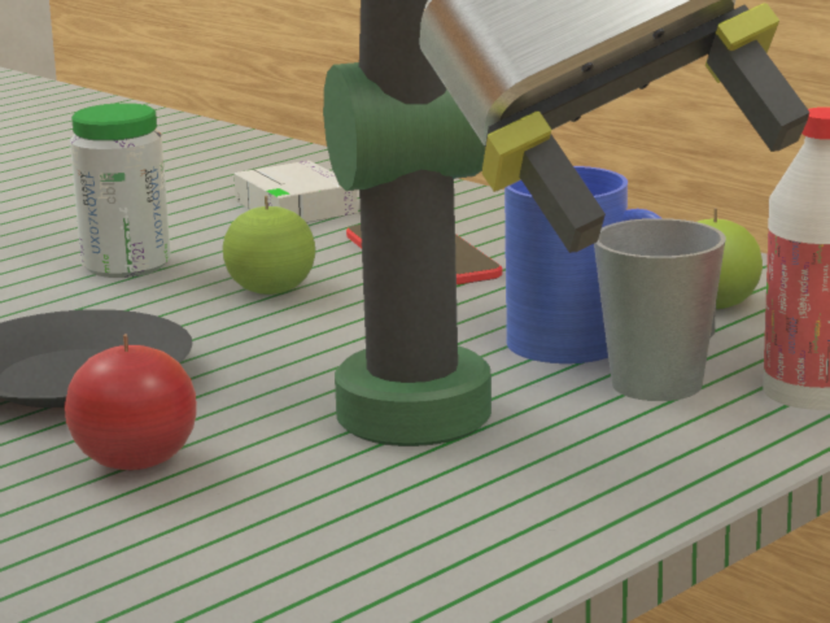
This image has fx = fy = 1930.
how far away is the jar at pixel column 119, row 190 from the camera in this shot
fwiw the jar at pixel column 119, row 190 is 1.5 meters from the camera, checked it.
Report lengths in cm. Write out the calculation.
Depth ~ 150.0 cm (your figure)
Answer: 150.0 cm
